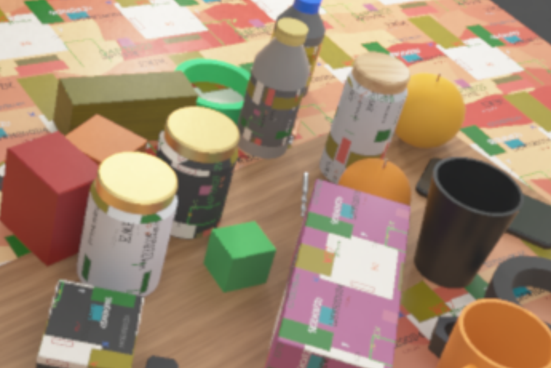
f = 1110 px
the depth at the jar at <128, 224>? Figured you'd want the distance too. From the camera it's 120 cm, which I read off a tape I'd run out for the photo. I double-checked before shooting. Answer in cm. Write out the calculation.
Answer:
Depth ≈ 120.0 cm (given)
So the depth is 120.0 cm.
